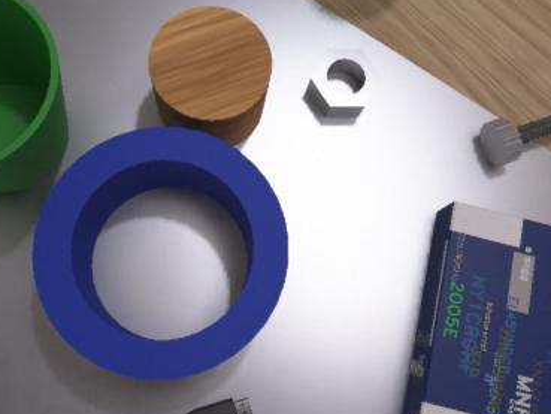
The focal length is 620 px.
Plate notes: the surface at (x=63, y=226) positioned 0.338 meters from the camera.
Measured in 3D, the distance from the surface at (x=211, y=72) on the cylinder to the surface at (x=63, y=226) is 0.124 meters.
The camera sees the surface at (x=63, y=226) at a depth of 0.338 meters.
